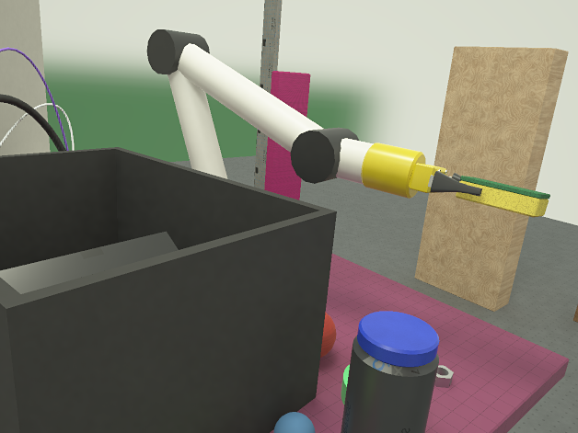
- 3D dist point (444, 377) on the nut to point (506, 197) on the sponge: 9 inches
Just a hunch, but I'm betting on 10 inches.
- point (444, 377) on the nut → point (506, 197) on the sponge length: 9 inches
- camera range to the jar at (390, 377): 14 inches
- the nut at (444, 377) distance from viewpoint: 22 inches
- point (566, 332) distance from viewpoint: 90 inches
